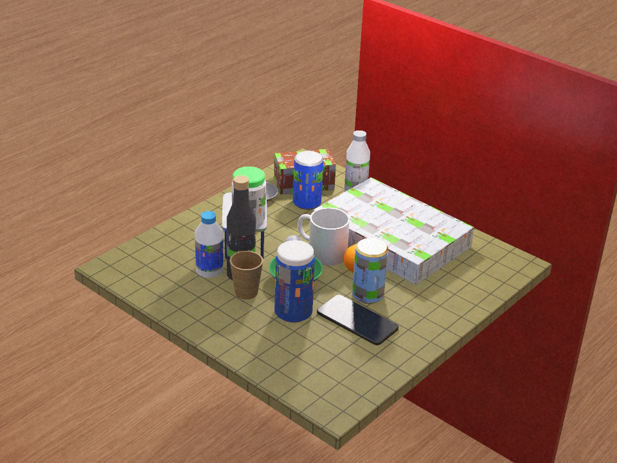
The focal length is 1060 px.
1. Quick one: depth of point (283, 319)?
2.1 meters from the camera.
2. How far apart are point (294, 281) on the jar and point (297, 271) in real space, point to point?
About 0.02 meters, straight-line.
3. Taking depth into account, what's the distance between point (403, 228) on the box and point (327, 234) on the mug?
They're about 0.18 meters apart.
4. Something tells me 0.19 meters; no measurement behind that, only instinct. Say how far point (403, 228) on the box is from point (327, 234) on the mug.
It comes to 0.18 meters.
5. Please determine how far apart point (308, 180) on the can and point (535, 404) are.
0.93 meters or so.
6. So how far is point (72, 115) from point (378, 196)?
Straight line: 2.49 meters.
